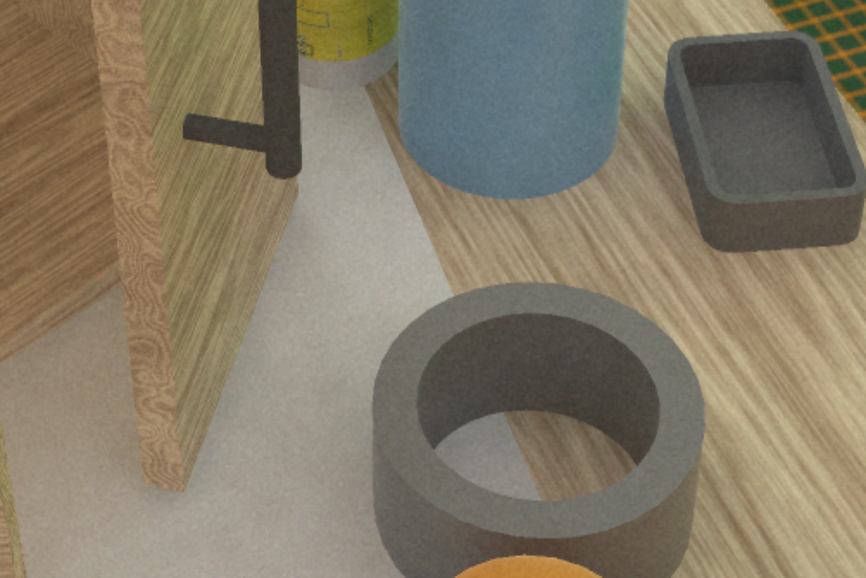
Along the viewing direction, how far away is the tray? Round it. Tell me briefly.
Depth: 89 centimetres.
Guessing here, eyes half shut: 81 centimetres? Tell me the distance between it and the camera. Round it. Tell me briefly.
Around 89 centimetres.
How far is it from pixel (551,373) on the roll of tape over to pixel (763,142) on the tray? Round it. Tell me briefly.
Estimated: 16 centimetres.
